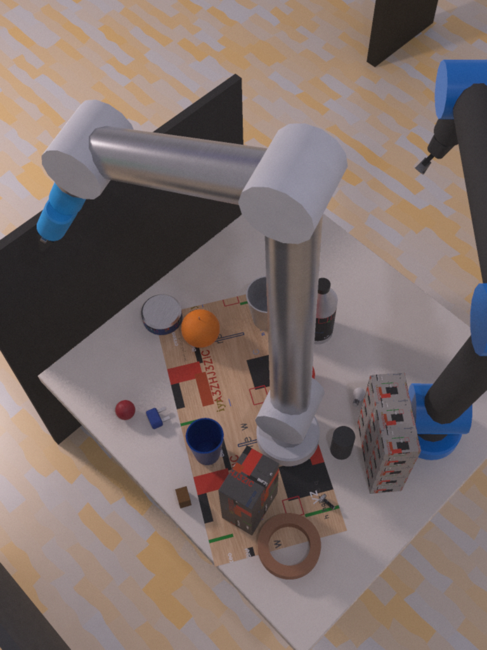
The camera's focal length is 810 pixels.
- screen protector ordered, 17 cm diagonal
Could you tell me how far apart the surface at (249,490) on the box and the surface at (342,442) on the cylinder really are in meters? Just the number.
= 0.23
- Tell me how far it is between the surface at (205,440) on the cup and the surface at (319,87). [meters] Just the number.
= 1.77
